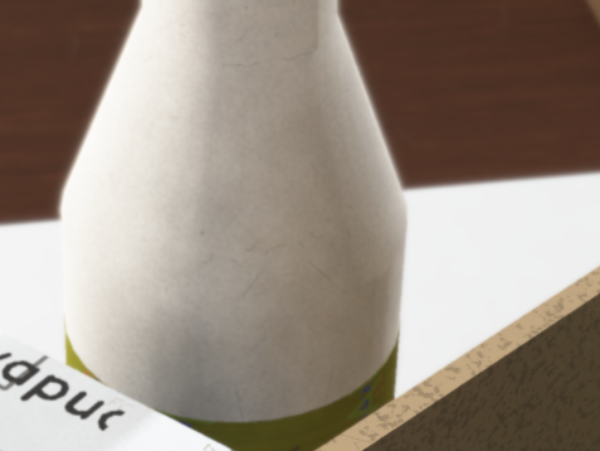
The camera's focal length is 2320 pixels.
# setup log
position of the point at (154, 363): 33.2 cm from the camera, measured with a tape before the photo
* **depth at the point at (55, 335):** 50.3 cm
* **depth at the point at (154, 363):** 33.2 cm
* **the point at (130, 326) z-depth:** 33.1 cm
